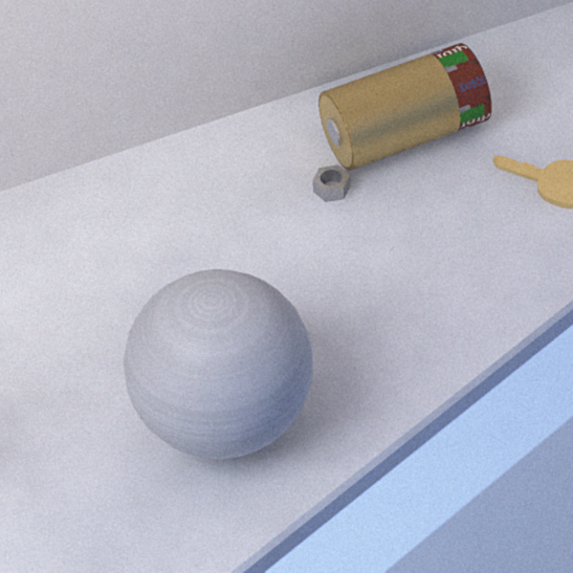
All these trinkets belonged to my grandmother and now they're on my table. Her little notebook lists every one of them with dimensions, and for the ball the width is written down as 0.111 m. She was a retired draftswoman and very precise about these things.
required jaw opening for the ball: 0.111 m
